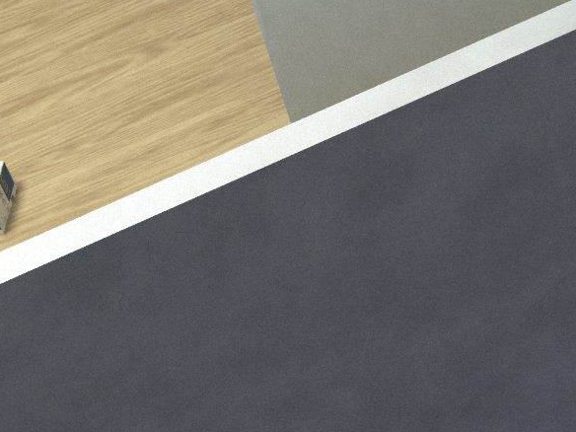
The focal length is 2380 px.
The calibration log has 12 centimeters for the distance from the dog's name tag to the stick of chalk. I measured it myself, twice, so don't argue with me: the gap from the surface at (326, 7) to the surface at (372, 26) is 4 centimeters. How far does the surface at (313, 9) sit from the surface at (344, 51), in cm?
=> around 5 centimeters
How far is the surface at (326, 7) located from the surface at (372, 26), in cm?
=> 4 centimeters
